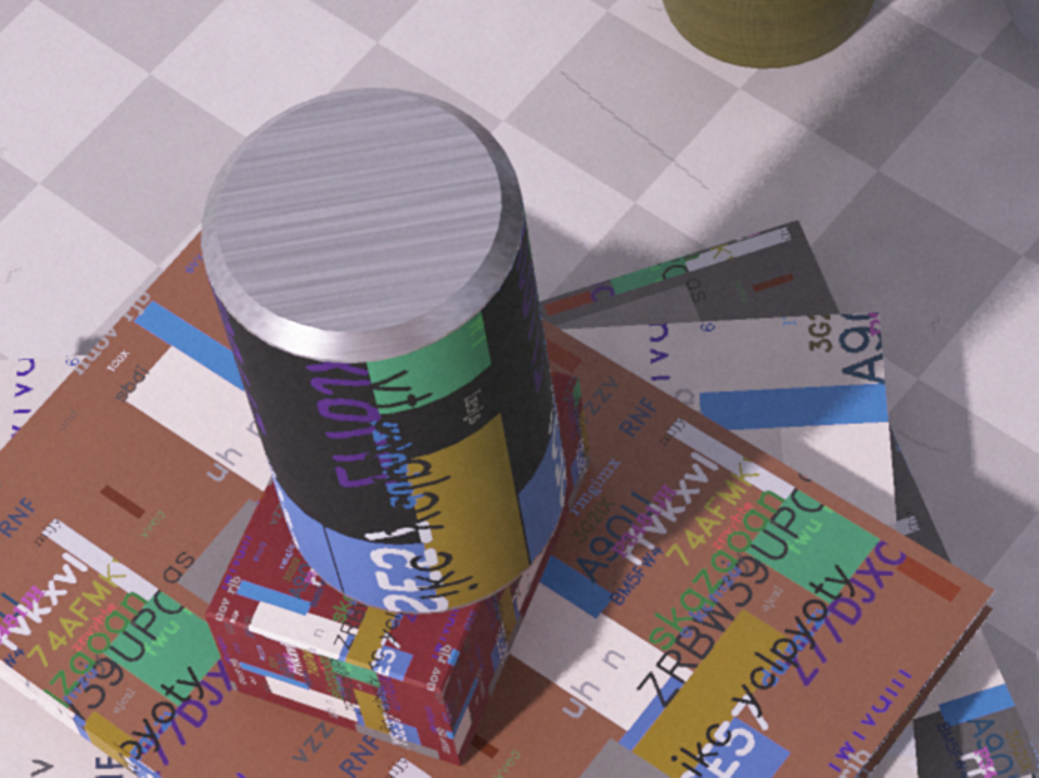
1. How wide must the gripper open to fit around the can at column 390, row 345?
6.4 cm
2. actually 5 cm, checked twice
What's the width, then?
5 cm
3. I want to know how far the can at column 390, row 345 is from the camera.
49.5 cm
